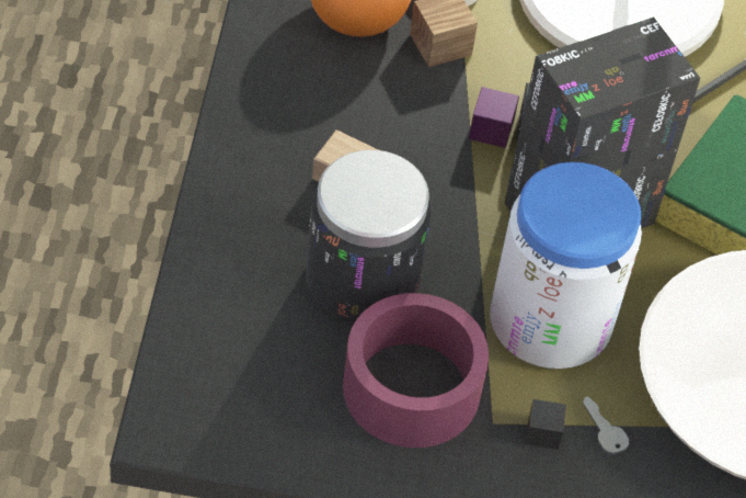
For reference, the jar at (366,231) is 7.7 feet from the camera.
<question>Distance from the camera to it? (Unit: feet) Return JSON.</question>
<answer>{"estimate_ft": 7.7}</answer>
